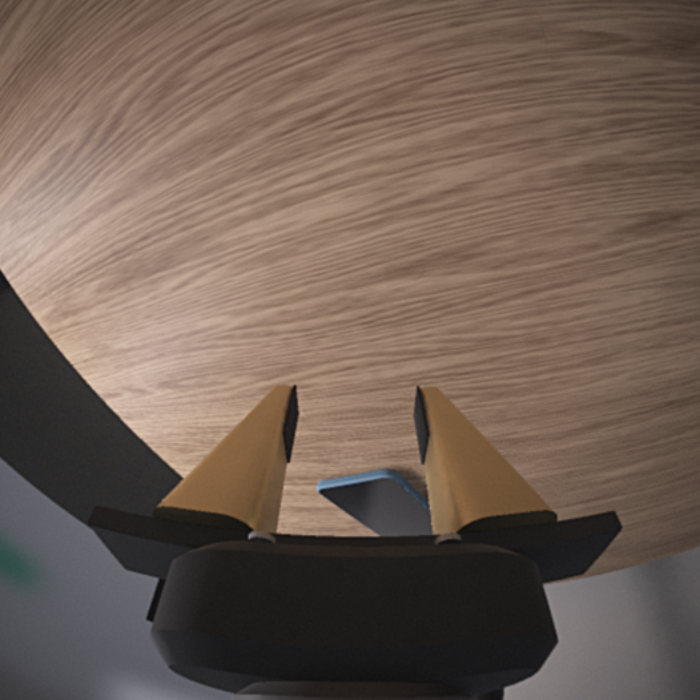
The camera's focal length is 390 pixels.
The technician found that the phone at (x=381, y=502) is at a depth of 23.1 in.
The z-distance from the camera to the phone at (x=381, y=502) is 23.1 in.
